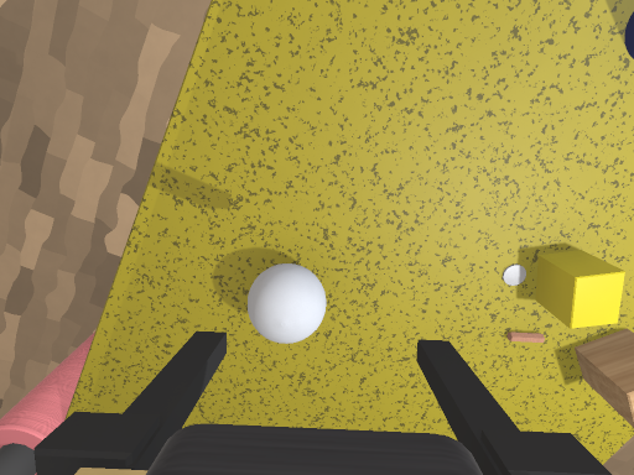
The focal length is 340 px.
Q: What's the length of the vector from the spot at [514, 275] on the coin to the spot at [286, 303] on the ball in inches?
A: 8.4
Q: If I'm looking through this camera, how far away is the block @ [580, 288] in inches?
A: 10.6
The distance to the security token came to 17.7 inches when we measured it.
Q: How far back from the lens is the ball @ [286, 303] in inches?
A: 10.2
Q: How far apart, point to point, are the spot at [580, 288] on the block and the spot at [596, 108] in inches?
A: 5.7
